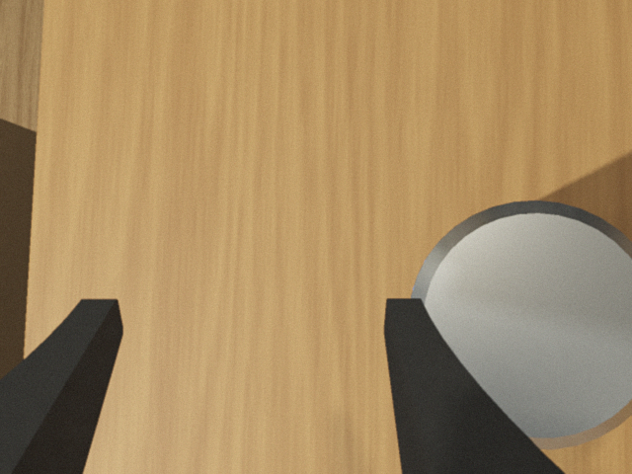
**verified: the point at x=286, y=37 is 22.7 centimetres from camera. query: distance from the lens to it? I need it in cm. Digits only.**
22.7

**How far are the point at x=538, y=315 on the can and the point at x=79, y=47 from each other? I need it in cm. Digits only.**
20.4

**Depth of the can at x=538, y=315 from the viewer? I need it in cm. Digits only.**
11.9

